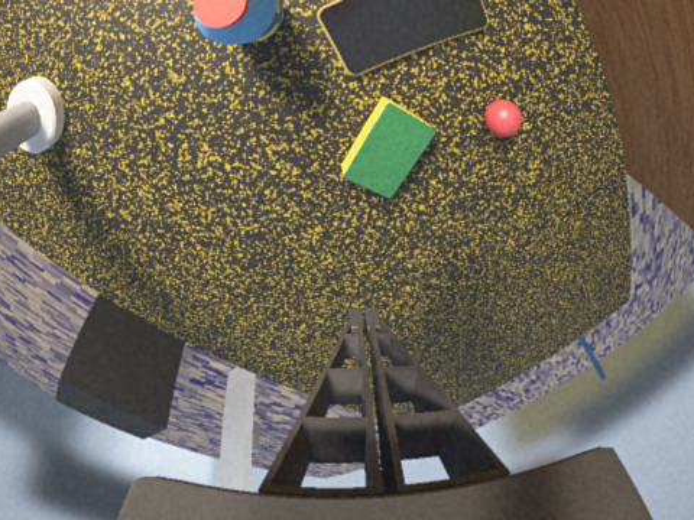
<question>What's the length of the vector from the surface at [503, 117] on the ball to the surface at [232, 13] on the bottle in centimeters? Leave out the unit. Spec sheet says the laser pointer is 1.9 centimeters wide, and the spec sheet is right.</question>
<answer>25.6</answer>
